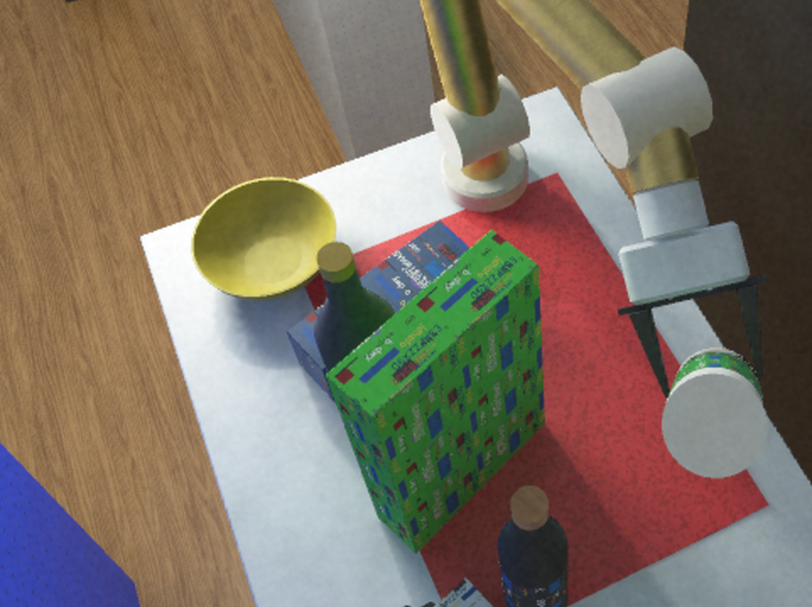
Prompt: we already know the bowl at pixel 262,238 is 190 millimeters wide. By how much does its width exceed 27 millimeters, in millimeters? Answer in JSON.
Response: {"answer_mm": 163}

